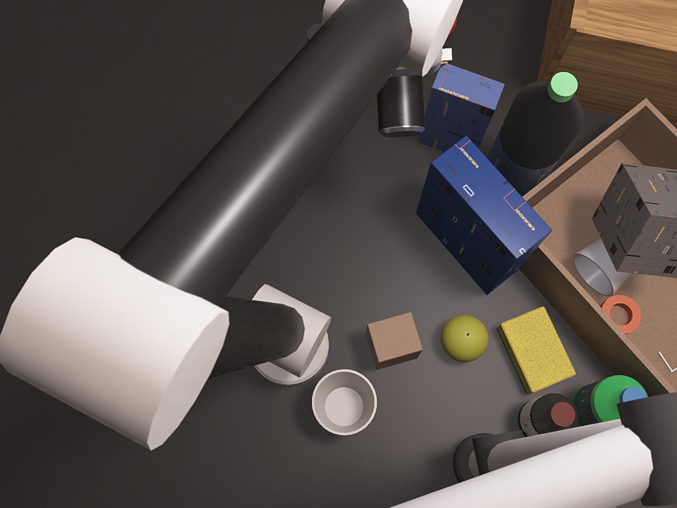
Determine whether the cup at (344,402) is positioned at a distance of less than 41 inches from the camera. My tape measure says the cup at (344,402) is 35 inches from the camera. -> yes
